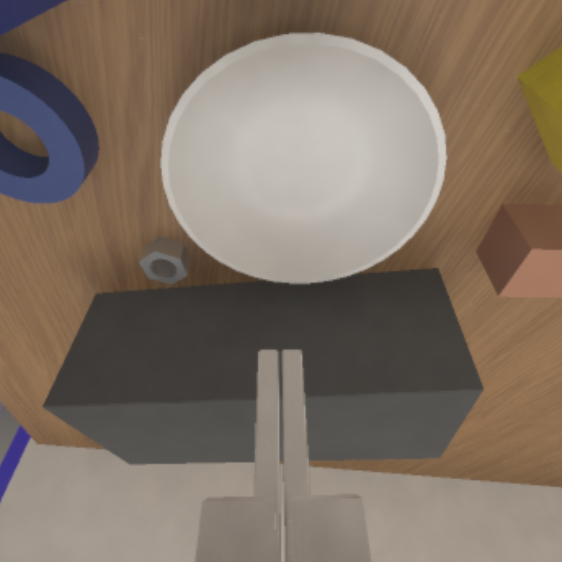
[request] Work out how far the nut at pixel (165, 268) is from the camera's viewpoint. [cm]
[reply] It's roughly 23.2 centimetres from the lens.
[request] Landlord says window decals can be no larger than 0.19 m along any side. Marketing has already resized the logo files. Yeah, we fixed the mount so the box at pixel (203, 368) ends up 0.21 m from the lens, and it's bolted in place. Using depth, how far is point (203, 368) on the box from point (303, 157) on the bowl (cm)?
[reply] 12.9 centimetres
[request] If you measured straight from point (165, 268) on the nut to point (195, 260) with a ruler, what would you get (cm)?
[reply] It comes to 1.9 centimetres.
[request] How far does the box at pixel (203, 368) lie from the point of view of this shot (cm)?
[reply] 21 centimetres.
